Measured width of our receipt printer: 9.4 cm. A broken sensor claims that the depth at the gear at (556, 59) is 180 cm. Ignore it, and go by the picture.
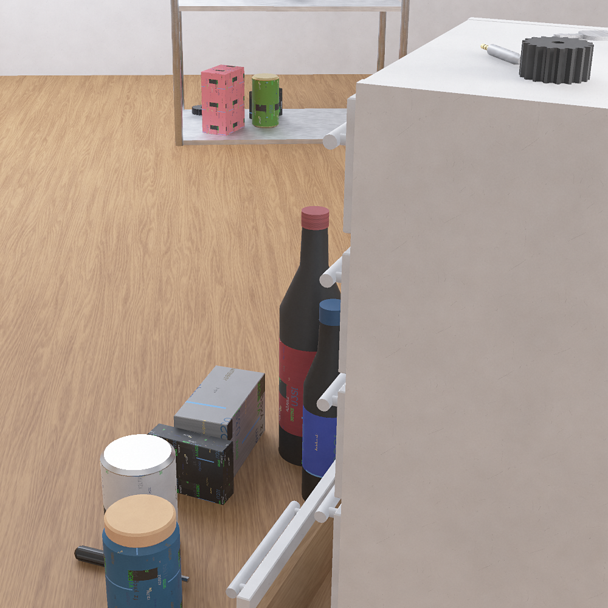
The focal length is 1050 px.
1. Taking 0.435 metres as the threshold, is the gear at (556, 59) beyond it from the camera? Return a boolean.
true
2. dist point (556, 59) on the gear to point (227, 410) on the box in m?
It comes to 0.648 metres.
